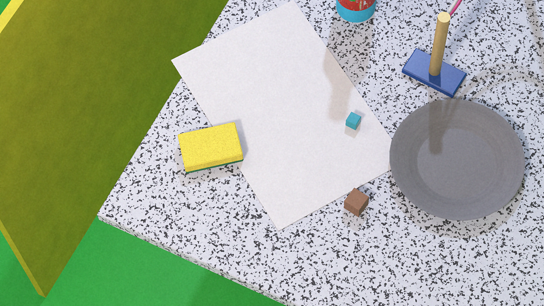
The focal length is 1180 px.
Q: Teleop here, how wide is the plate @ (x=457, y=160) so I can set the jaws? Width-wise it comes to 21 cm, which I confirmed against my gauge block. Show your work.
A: Real size ≈ 21.0 cm (from the question)
No estimate is needed, so the answer is 21.0 cm.
